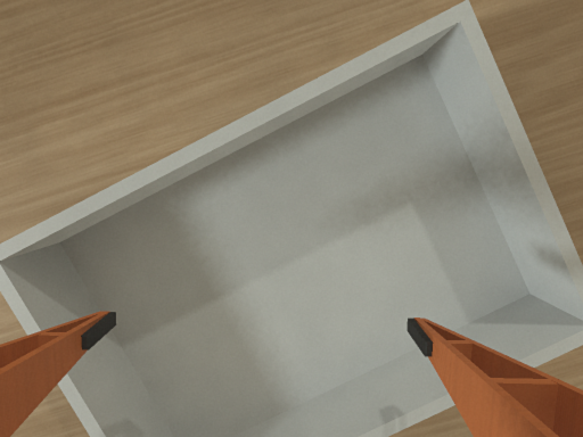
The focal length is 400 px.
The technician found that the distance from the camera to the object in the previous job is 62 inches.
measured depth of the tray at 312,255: 8.3 inches
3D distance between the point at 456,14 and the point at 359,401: 7 inches
